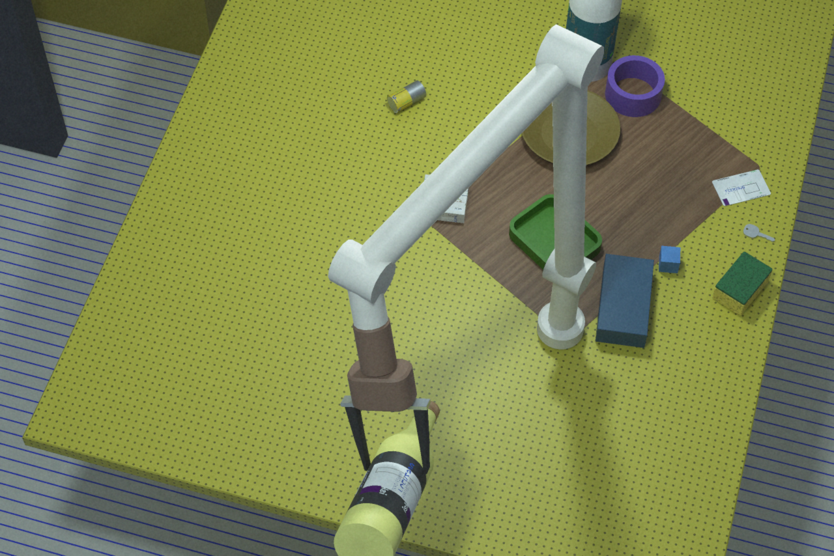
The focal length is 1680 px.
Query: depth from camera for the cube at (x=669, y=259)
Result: around 8.9 feet
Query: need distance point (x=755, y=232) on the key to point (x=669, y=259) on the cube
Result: around 0.6 feet
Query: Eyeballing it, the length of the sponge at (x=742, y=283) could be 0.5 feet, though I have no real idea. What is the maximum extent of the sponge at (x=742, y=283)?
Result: around 0.3 feet
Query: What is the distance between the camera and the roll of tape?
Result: around 9.6 feet
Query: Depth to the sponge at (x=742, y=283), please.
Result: around 8.8 feet
